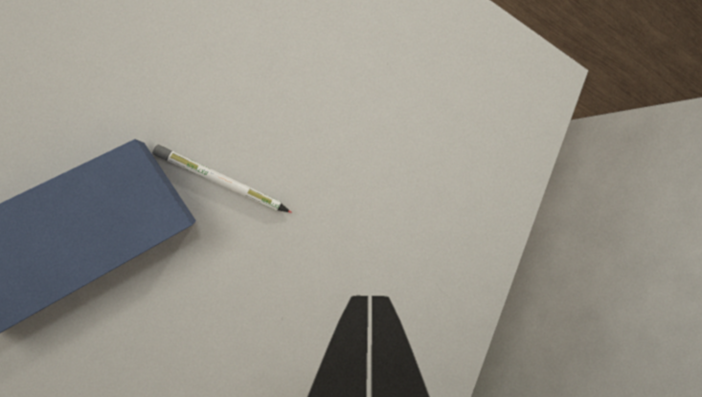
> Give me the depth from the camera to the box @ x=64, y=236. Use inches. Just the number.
12.8
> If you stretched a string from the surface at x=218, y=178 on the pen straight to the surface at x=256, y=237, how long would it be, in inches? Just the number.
2.8
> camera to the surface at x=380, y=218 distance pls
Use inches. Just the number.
17.5
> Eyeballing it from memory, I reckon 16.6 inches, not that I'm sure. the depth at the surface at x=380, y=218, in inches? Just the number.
17.5
